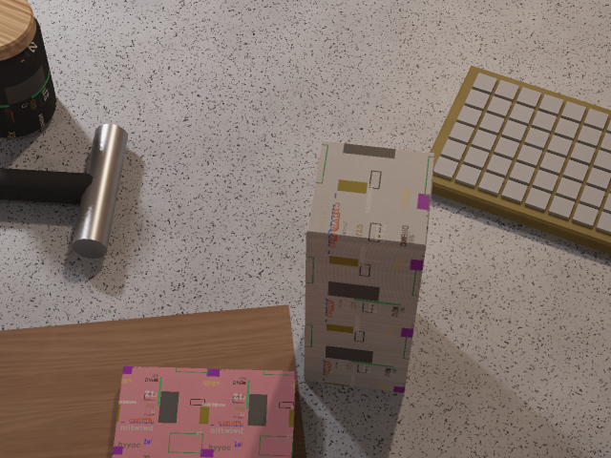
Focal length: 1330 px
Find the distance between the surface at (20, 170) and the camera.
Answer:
40.5 inches
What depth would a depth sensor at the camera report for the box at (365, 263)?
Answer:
32.2 inches
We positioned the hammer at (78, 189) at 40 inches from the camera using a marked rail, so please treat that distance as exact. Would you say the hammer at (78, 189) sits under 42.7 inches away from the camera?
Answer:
yes
